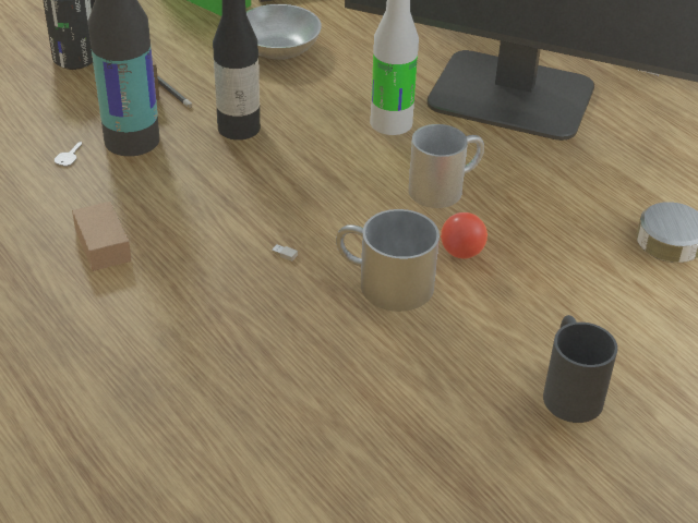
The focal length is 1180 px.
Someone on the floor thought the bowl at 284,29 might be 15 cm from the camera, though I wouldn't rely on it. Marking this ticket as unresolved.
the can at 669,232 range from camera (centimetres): 145.4
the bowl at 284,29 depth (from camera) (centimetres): 184.1
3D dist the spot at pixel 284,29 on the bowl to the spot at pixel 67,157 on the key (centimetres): 43.5
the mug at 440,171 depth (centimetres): 149.5
